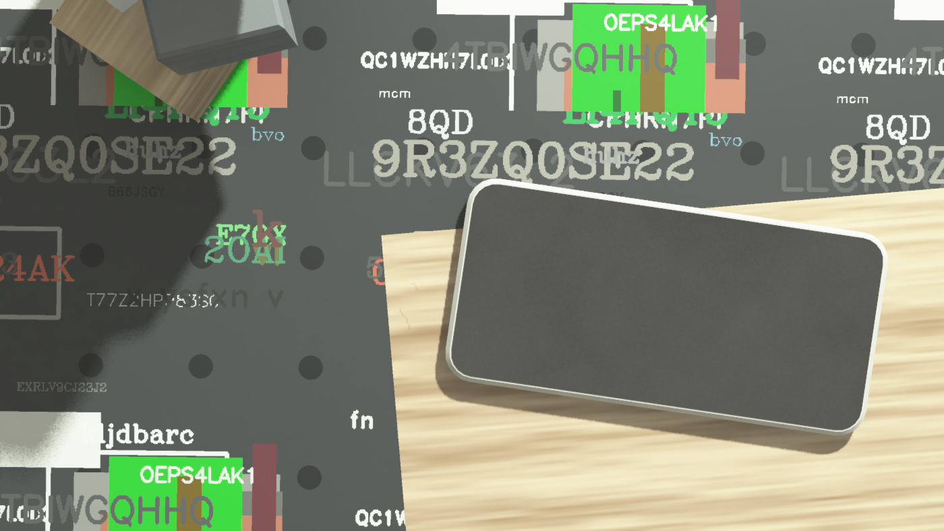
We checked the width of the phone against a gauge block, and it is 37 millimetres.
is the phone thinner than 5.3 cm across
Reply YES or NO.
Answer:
YES
